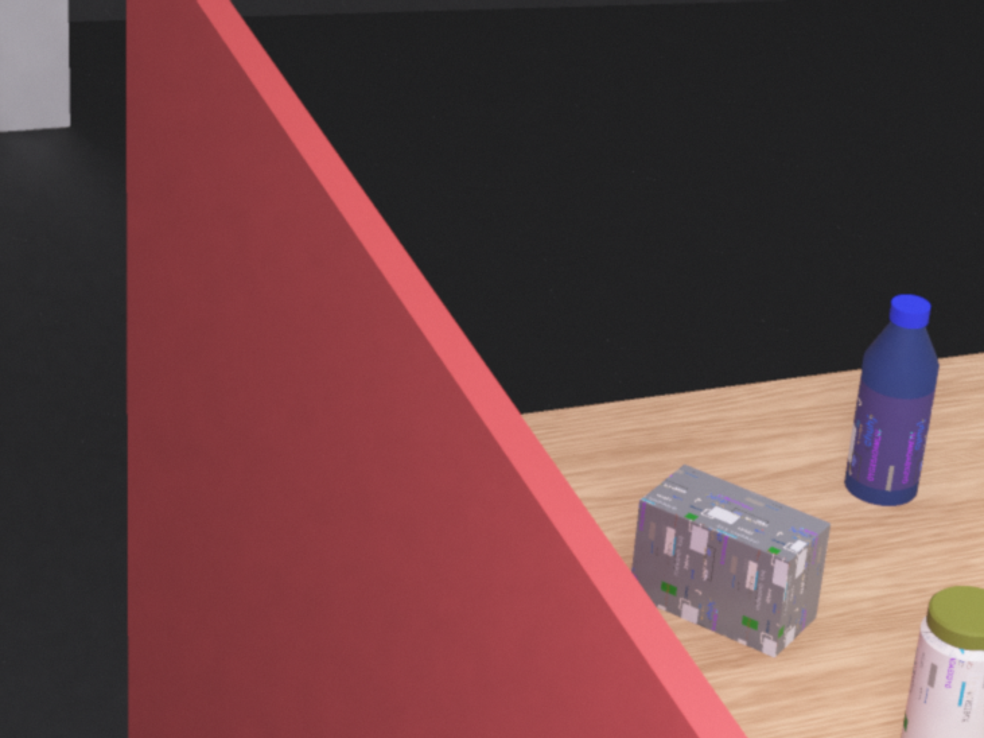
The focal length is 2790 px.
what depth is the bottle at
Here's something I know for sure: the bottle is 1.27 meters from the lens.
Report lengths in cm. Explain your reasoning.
Distance from the camera = 127.0 cm (from the question)
There's nothing to calculate: the depth is 127.0 cm.
